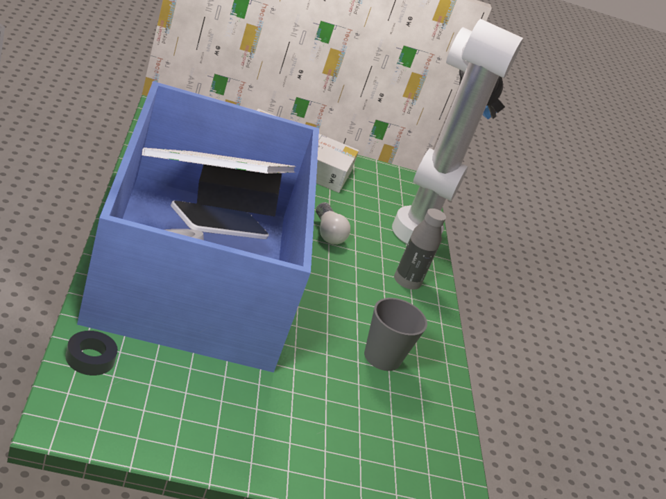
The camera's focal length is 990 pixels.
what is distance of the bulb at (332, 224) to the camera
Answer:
156 centimetres.
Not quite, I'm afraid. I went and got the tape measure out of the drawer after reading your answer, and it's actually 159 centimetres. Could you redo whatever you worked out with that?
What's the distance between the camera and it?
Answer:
159 centimetres.
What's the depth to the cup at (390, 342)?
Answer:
136 centimetres.
